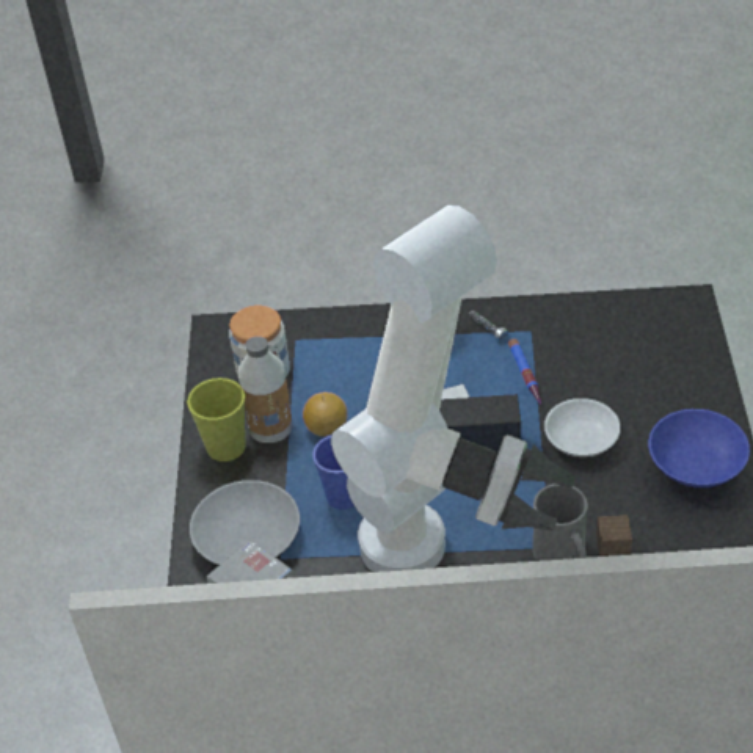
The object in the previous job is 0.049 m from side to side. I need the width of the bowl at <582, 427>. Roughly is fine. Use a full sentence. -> For the bowl at <582, 427>, the width is 0.1 m.
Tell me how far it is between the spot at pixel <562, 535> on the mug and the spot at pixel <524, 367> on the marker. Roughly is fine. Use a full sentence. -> A string stretched from the spot at pixel <562, 535> on the mug to the spot at pixel <524, 367> on the marker would measure 0.4 m.
